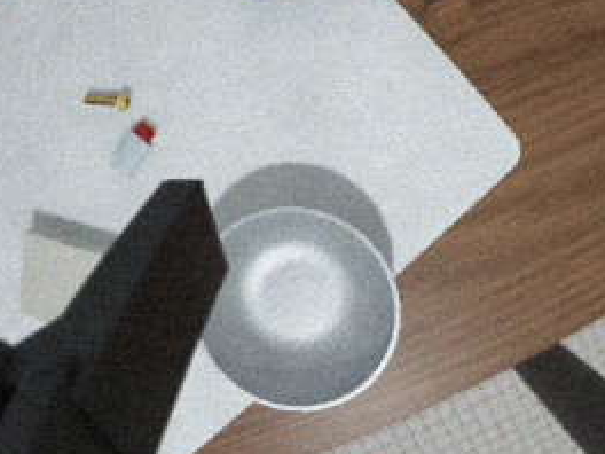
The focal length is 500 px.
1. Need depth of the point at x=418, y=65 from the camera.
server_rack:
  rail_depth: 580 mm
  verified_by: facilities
Its depth is about 307 mm.
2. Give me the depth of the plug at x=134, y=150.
I'd say 323 mm.
